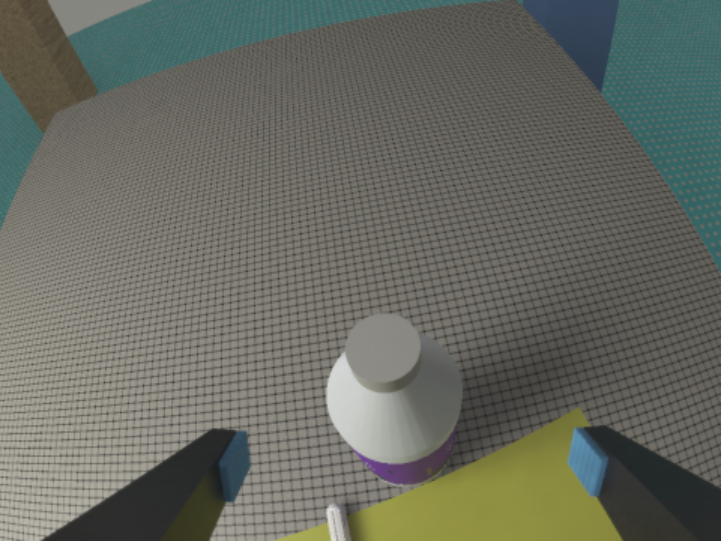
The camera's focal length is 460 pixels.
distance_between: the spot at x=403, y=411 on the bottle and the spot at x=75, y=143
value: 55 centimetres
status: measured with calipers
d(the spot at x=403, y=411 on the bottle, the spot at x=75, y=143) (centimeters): 55
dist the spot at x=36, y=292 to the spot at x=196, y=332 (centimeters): 19.7
